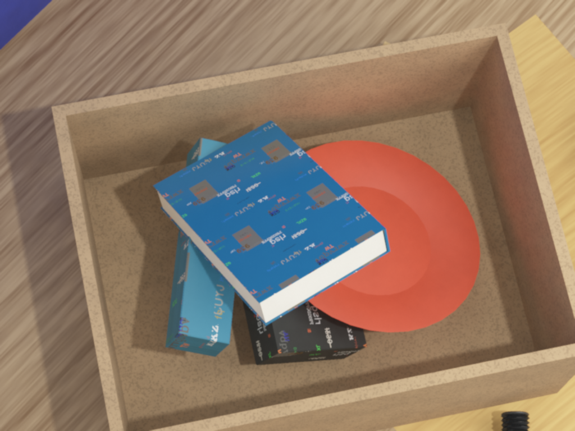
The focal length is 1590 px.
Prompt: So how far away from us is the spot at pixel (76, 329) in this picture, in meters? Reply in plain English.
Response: Roughly 1.47 metres.

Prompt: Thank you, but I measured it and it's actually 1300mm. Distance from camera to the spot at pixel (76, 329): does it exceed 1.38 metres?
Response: No.

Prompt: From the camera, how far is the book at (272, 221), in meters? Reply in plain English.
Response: 1.17 metres from the camera.

